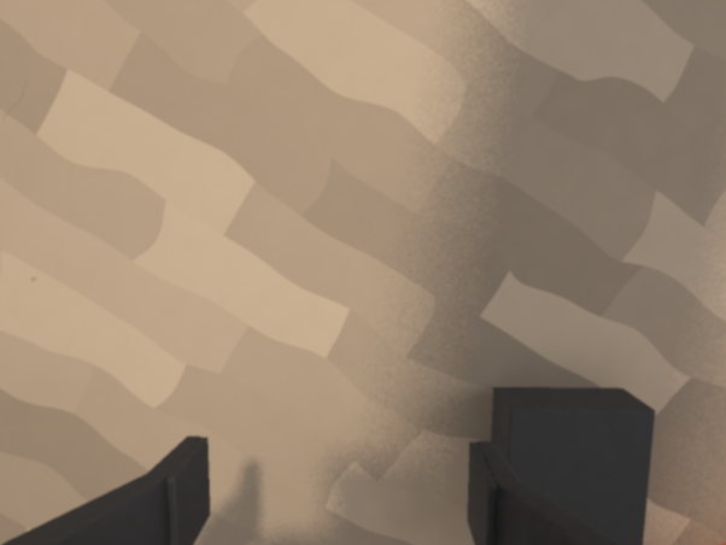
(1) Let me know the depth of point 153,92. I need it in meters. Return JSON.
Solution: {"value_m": 0.2}
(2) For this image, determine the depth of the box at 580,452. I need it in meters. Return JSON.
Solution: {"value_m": 0.192}
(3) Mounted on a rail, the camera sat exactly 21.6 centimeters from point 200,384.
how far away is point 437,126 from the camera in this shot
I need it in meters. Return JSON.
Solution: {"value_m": 0.202}
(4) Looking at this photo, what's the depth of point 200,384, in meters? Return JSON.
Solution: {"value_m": 0.216}
